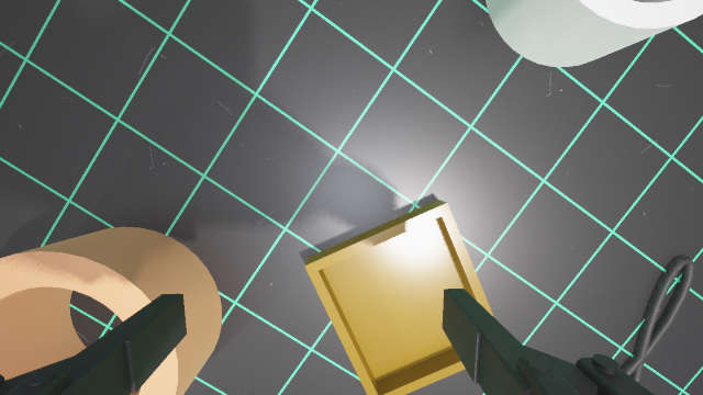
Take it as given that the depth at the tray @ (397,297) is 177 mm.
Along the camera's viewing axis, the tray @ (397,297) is 177 mm out.
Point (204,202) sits 170 mm from the camera.
